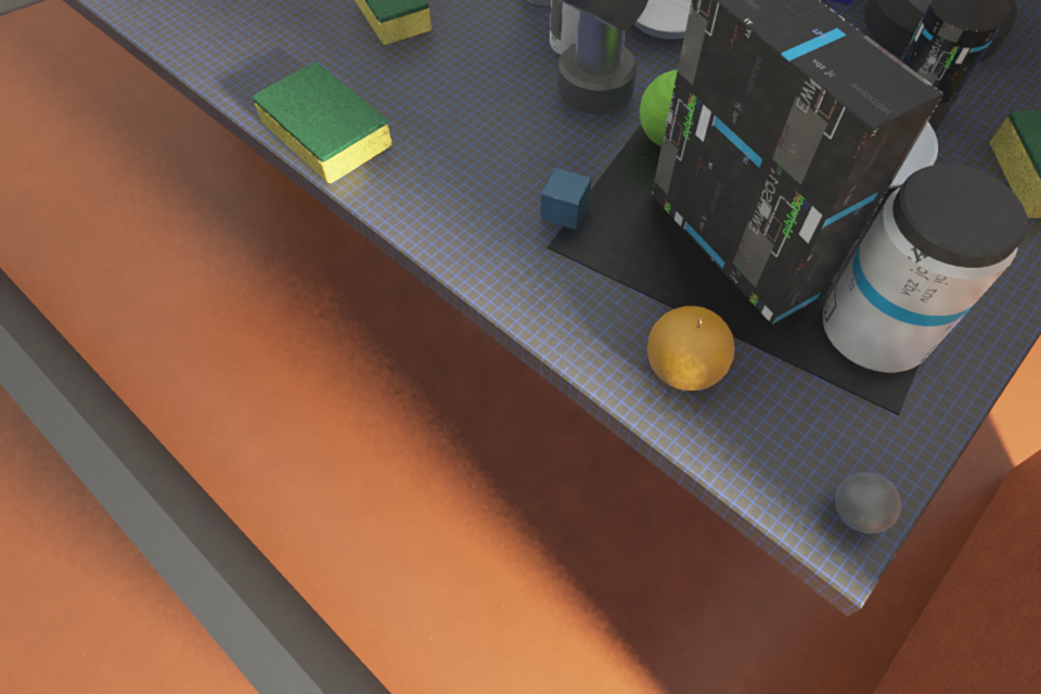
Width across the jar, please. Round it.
9 centimetres

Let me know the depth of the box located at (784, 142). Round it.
50 centimetres

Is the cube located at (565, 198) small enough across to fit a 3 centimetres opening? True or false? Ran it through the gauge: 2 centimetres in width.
true

